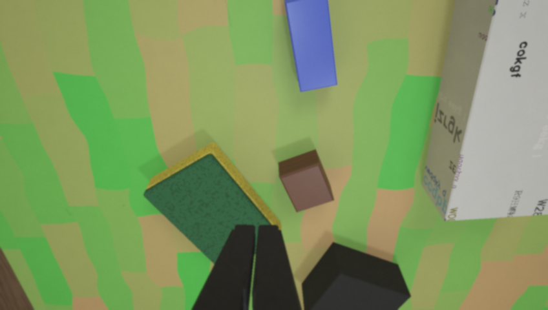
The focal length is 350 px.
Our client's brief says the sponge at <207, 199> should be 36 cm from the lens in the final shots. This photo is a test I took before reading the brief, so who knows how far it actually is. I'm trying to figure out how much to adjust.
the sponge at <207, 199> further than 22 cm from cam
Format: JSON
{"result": true}
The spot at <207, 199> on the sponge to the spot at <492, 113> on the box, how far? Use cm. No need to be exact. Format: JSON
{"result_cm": 21}
